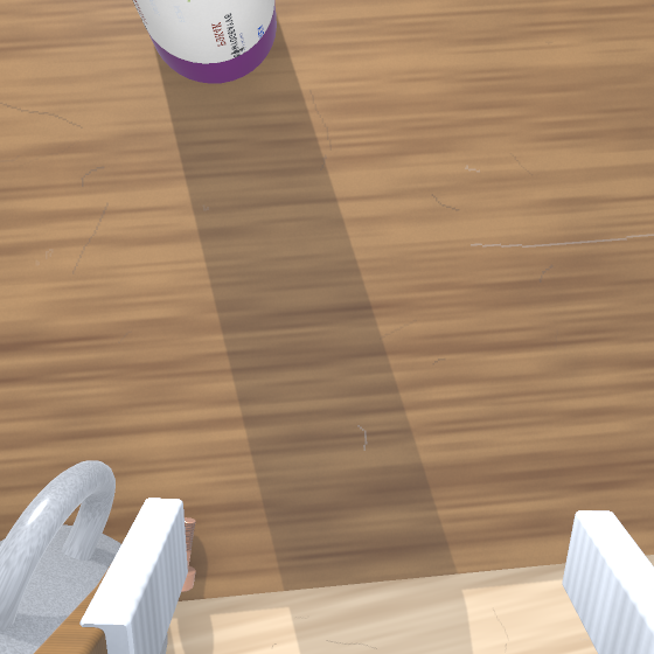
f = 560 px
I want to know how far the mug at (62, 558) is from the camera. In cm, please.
18
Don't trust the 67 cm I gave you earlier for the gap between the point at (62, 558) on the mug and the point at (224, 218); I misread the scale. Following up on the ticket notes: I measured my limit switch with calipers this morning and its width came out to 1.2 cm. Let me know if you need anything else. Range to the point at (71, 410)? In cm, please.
21.3
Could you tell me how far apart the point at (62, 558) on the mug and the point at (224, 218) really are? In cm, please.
13.3
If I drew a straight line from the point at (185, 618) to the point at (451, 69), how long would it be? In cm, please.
24.1
